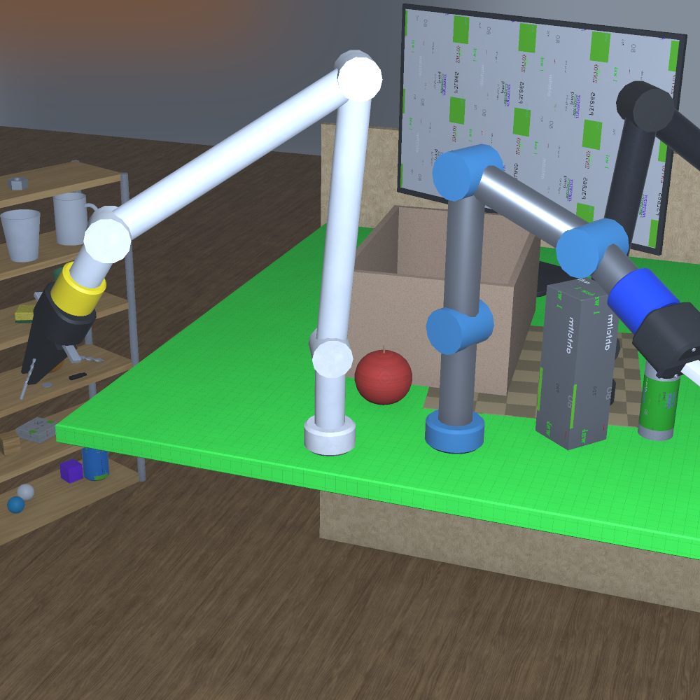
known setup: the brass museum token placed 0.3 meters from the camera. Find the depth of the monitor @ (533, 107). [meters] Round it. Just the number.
2.1
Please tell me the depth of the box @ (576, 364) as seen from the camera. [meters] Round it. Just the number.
1.5
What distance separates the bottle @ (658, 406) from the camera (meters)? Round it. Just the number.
1.6
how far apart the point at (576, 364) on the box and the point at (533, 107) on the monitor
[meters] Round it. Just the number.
0.8
